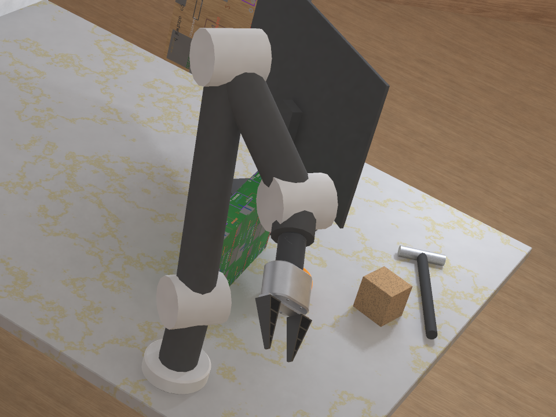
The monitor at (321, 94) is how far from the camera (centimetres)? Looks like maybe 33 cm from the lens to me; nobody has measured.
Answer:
284
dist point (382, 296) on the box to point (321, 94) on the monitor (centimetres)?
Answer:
46
